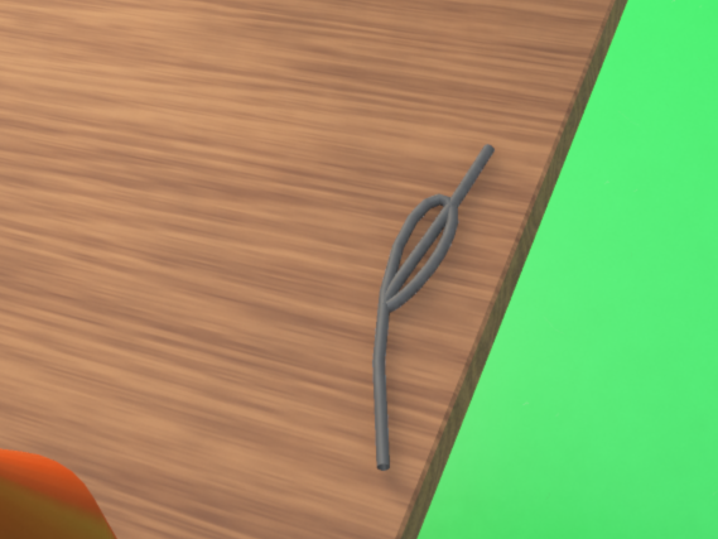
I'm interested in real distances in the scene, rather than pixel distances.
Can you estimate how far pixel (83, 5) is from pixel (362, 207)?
11.5 inches

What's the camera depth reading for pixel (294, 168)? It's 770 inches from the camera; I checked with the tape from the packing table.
770 inches can't be right. It looks like about 35.7 inches.

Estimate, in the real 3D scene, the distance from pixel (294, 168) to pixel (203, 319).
4.7 inches

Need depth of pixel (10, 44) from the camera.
40.2 inches

